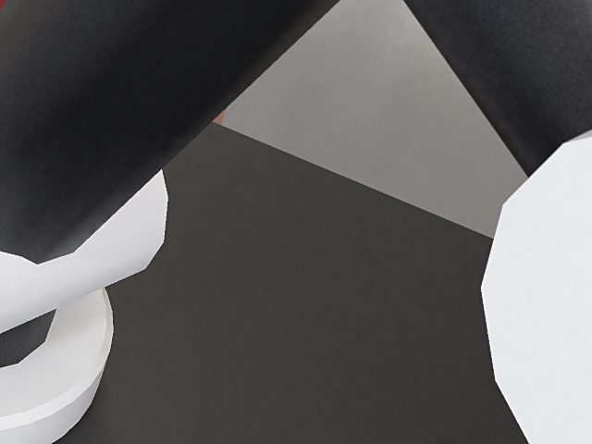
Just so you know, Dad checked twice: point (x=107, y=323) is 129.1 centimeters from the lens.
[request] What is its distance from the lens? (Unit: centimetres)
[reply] 129.1 centimeters
